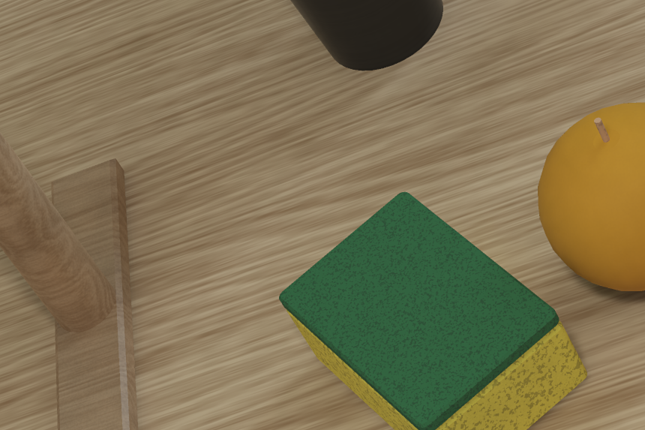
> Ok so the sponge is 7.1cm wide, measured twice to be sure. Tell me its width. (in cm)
7.1cm
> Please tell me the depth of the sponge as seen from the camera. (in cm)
86.2cm
